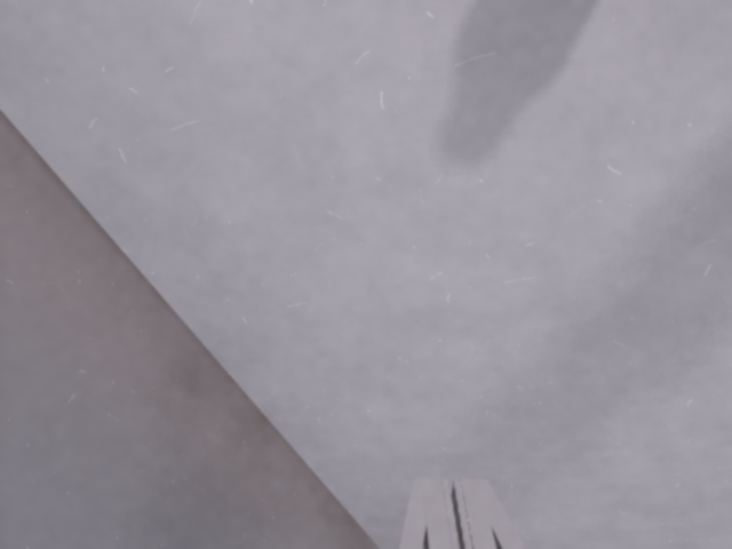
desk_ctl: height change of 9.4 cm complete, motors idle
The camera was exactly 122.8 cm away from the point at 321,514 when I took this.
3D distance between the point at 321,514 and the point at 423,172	98.6 cm
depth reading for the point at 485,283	51.6 cm
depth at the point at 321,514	122.8 cm
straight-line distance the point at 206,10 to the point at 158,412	57.2 cm
